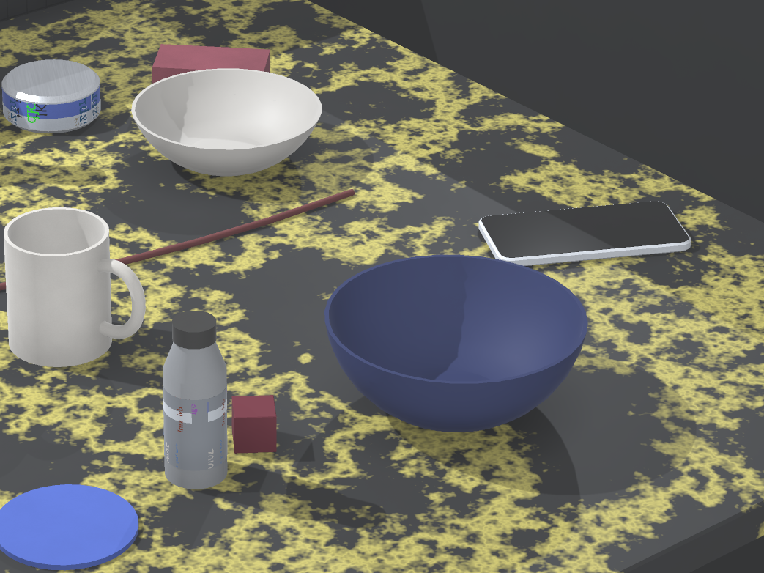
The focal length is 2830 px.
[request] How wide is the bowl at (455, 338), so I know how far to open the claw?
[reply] Somewhere near 0.18 metres.
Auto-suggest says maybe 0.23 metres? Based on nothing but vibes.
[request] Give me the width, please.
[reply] Around 0.18 metres across.
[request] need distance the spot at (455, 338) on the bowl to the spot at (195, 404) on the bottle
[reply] Around 0.26 metres.
